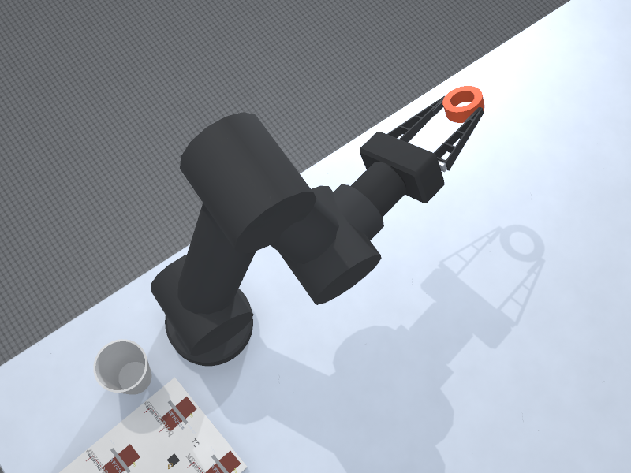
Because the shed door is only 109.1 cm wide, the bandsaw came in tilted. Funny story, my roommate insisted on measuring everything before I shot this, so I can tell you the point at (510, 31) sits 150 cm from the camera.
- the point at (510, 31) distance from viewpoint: 150 cm.
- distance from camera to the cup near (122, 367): 74.1 cm.
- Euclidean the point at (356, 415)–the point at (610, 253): 36.2 cm.
